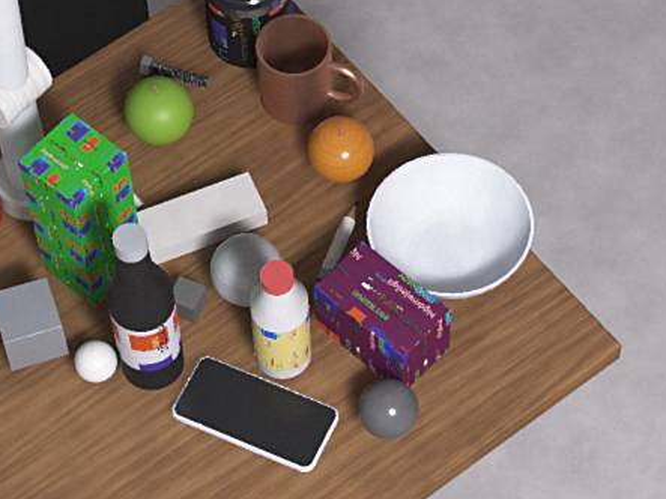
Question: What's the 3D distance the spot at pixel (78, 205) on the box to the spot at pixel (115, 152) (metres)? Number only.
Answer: 0.06

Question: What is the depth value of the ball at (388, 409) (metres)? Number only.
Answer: 2.16

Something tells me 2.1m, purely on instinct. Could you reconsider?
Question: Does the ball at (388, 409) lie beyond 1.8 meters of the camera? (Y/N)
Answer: Y

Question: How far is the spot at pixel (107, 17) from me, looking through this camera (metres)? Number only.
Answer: 2.88

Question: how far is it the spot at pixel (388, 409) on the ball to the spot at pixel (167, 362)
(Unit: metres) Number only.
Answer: 0.21

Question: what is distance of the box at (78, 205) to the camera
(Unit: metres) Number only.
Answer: 2.12

